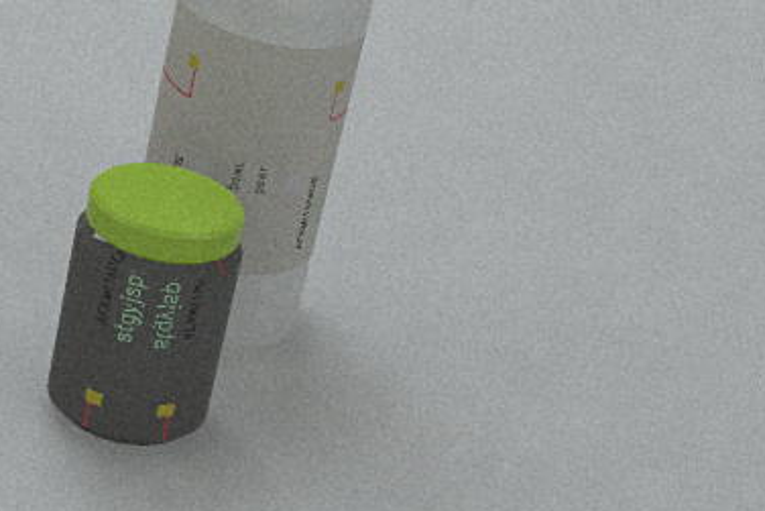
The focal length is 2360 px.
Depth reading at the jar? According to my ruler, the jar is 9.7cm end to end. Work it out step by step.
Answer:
Real size ~ 9.7 cm, as given
Edge pixels: (122, 443), (172, 167)
Size in the image = sqrt((172 - 122)**2 + (443 - 167)**2) = 280 px
Distance from the camera = focal length * real size / size in the image = 2360 * 9.7 / 280 = 81.8 cm
